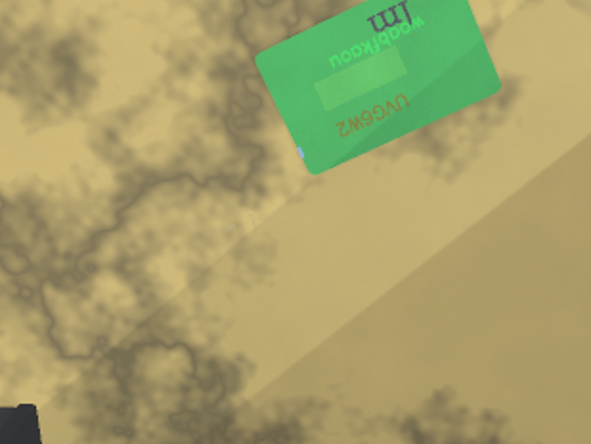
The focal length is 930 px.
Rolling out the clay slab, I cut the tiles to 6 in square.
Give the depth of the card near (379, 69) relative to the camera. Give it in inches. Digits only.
15
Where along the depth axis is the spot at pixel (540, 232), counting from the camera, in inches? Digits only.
15.5
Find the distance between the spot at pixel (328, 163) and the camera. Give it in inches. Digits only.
15.4
